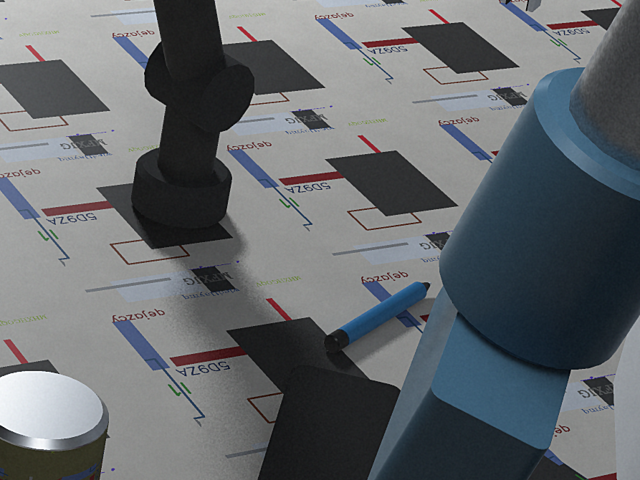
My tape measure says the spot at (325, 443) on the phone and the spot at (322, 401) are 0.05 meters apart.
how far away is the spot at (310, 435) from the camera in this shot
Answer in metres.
1.58 meters
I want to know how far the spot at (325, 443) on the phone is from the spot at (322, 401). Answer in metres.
0.05 meters
